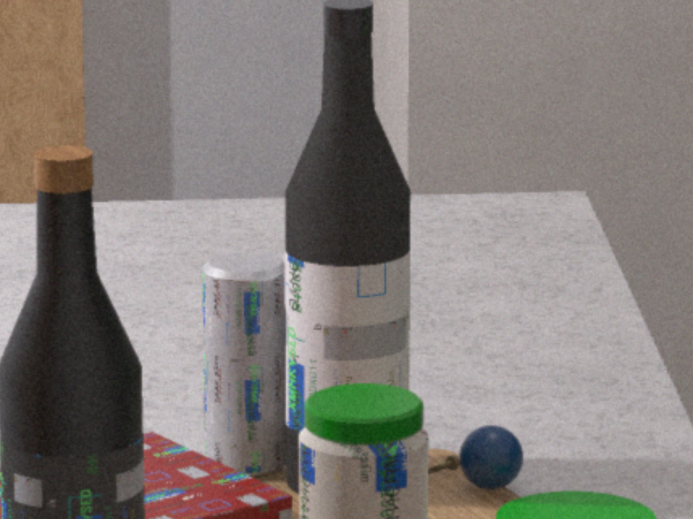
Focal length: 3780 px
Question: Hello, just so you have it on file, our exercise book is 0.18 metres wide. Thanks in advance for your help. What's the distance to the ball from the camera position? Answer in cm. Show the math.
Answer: True size ≈ 3.8 cm
Edge pixels: (459, 457), (522, 457)
Apparent size = 522 - 459 = 63 px
Depth = focal length · true size / apparent size = 3780 · 3.8 / 63 = 228.0 cm
